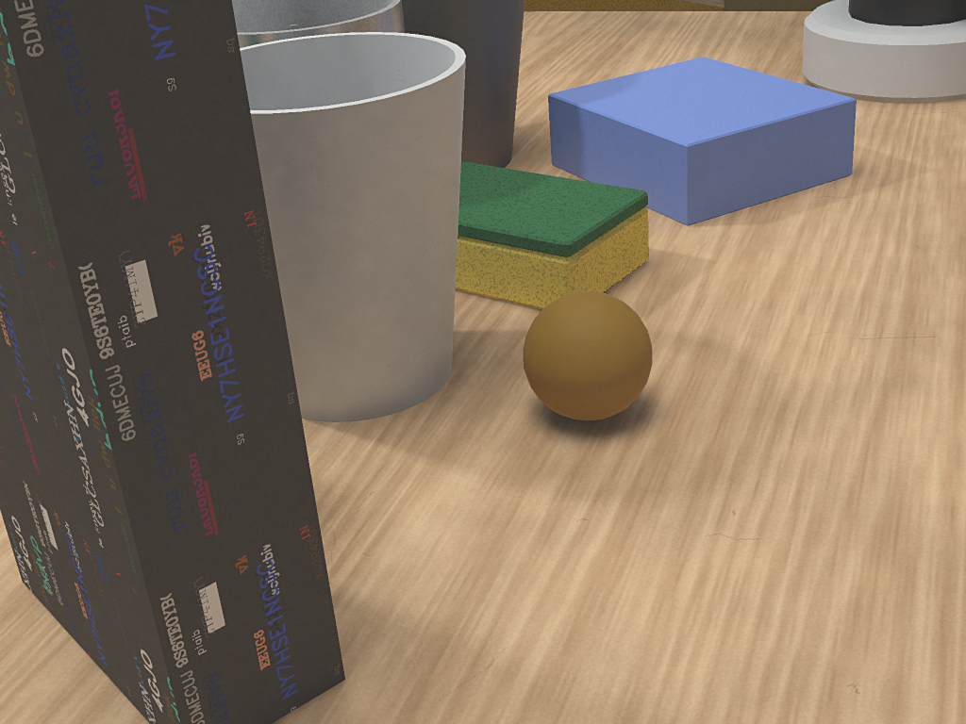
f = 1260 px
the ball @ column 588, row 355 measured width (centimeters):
3.8
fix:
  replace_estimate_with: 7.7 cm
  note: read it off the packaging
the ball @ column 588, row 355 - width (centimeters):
7.7
